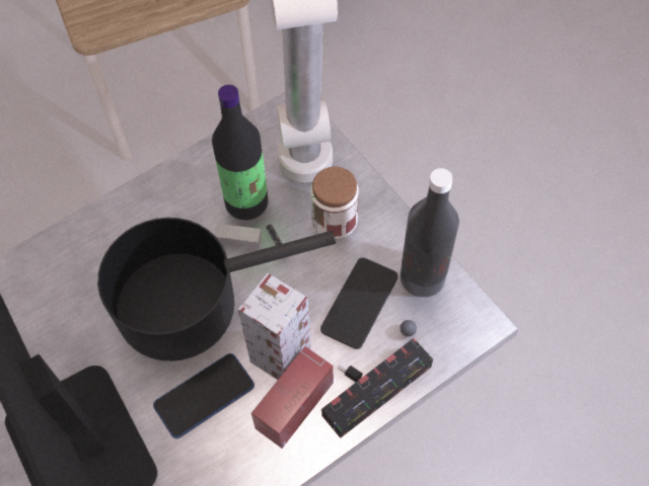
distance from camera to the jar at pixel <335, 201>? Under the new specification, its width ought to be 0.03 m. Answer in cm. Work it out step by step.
Real size: about 7.3 cm
Edge pixels: (311, 203), (357, 203)
Size in the image = 357 - 311 = 46 px
Focal length: about 900 px
Distance from the camera = focal length * real size / size in the image = 900 * 7.3 / 46 = 142.8 cm
